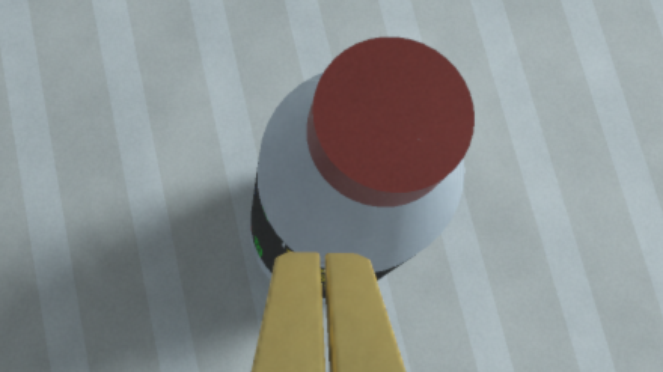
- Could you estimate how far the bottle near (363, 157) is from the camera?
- It's about 152 millimetres away.
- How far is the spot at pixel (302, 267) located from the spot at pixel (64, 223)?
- Roughly 181 millimetres.
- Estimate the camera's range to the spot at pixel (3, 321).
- It's roughly 256 millimetres from the lens.
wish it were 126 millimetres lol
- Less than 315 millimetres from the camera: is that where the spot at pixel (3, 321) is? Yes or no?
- yes
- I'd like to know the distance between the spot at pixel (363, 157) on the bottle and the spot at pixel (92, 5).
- Looks like 166 millimetres.
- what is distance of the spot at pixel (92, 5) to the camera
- The camera is 282 millimetres from the spot at pixel (92, 5).
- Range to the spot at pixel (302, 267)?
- 103 millimetres, roughly.
